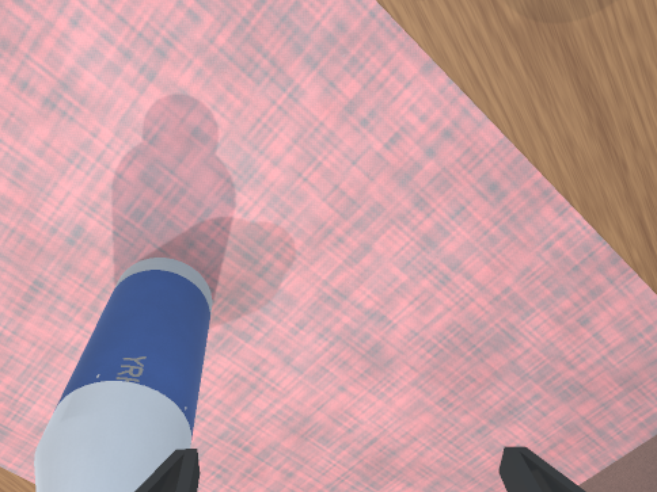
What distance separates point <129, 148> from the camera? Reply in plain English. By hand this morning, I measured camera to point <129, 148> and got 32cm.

32cm.

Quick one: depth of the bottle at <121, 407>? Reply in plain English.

It's 22.3cm away.

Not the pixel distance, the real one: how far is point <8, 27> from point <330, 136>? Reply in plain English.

19cm

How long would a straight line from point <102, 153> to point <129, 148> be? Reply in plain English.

It comes to 1.7cm.

